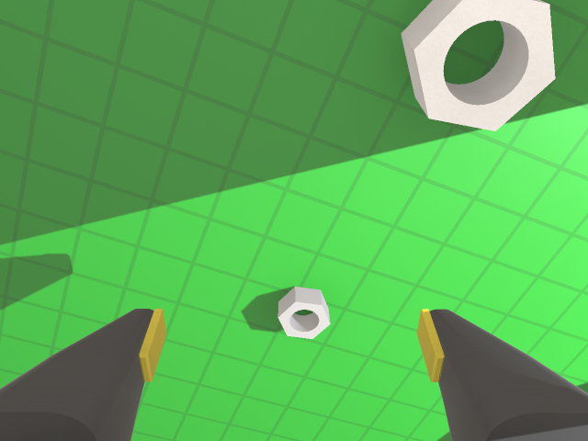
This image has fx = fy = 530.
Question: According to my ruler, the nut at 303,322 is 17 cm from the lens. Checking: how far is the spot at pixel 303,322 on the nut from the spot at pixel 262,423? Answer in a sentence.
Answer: The distance from the spot at pixel 303,322 on the nut to the spot at pixel 262,423 is 5.6 cm.

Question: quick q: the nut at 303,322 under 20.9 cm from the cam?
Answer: yes

